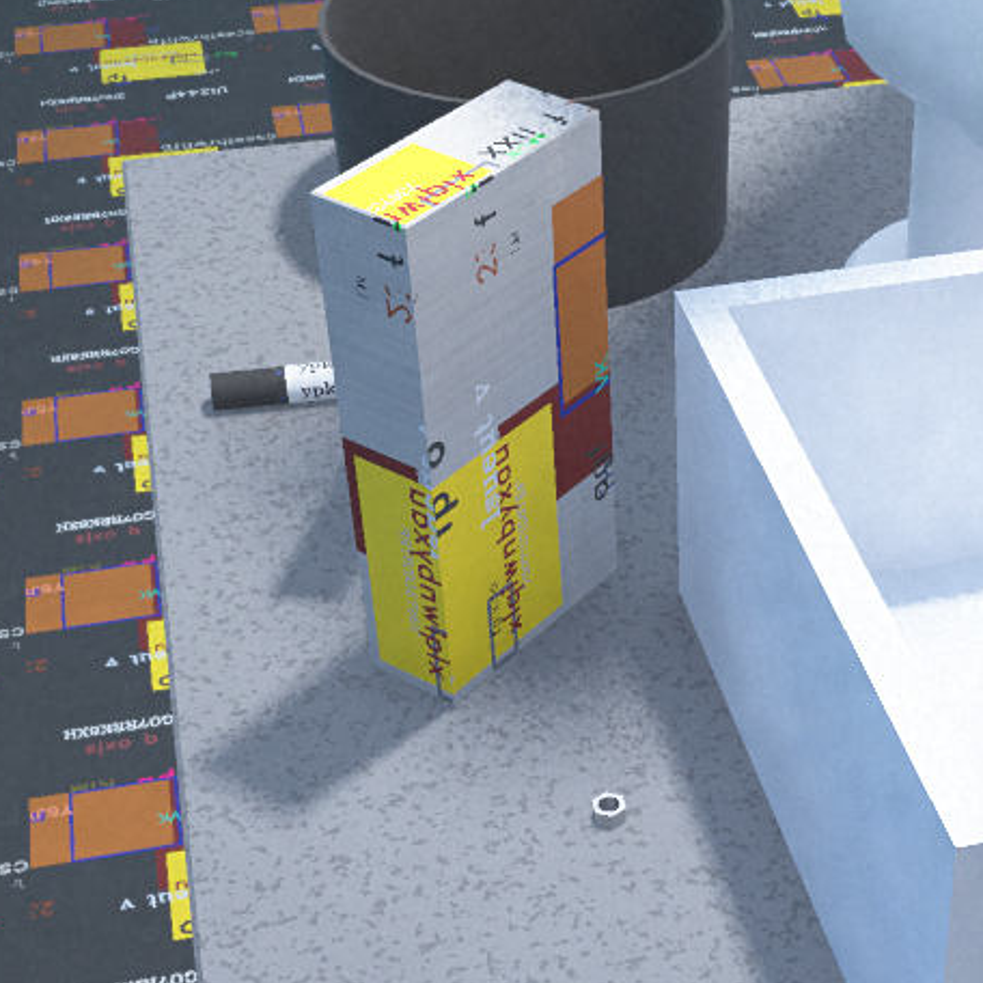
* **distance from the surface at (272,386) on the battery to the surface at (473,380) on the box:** 21.1 centimeters
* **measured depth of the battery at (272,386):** 86.4 centimeters
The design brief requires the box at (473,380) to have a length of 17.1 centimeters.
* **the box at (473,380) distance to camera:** 68.1 centimeters
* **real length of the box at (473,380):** 18.5 centimeters
